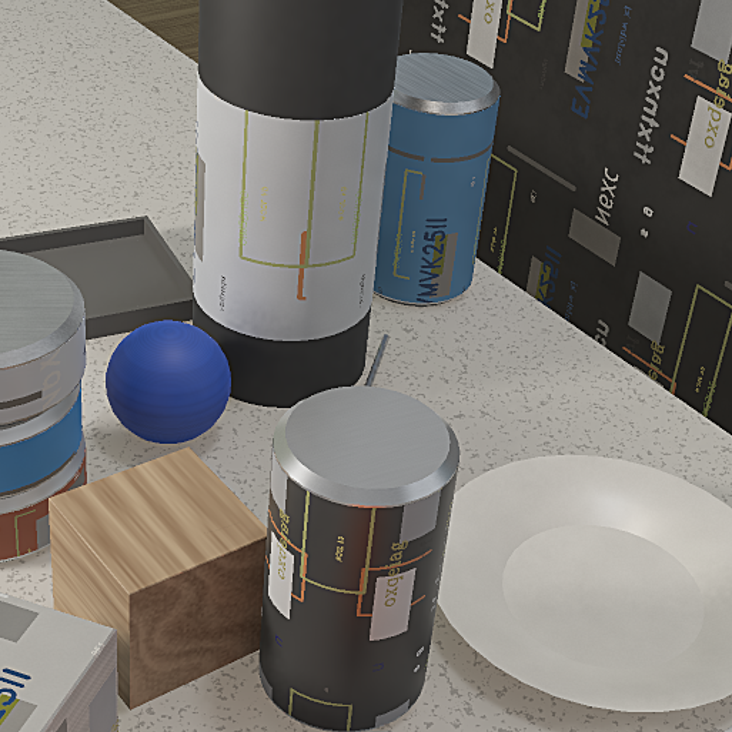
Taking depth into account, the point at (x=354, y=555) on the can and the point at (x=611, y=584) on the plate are 6.9 inches apart.
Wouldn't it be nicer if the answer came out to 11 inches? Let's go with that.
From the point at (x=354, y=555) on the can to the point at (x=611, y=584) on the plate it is 6.9 inches.
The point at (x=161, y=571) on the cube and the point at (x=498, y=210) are 32.8 inches apart.
